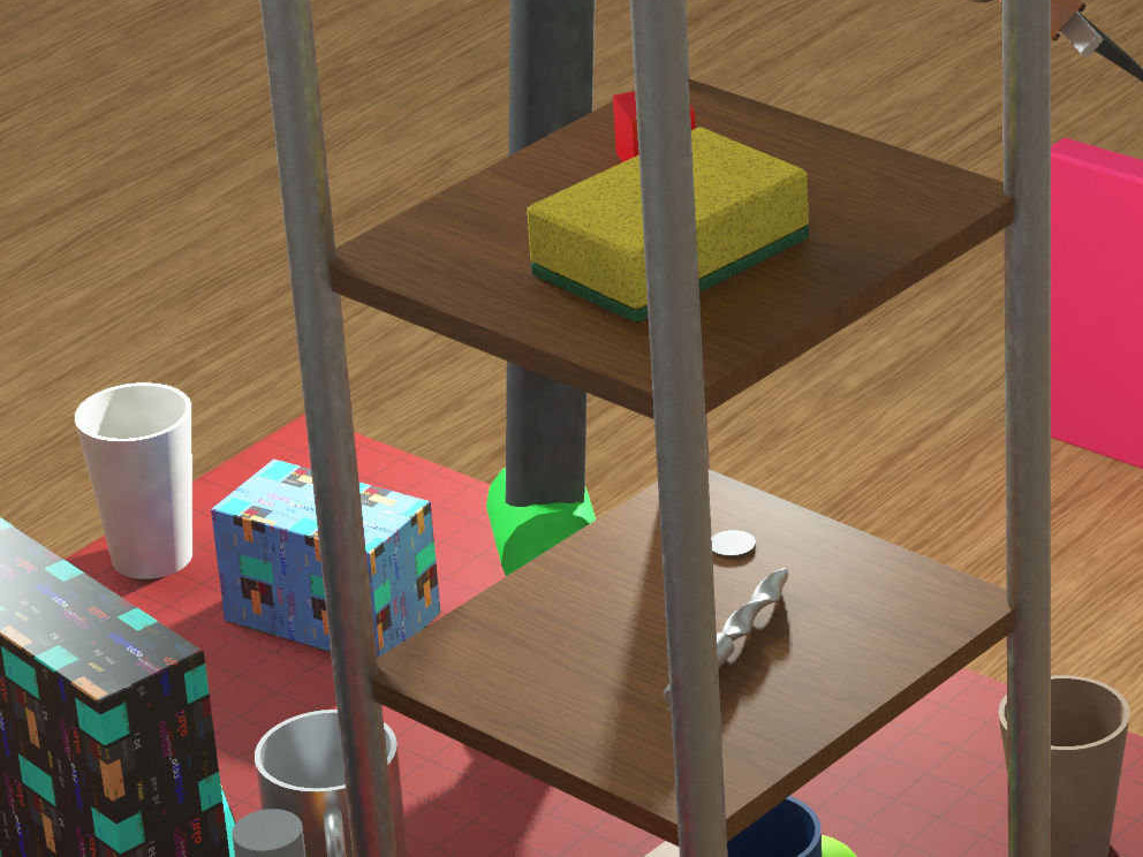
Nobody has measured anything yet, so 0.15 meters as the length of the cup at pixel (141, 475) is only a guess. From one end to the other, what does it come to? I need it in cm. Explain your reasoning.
Depth: about 243.5 cm
Endpoints: (132, 384), (135, 577)
Apparent span = sqrt((135 - 132)^2 + (577 - 384)^2) = 193 px
Focal length: about 3910 px
Actual span = depth * apparent span / focal length = 243.5 * 193 / 3910 = 12.0 cm
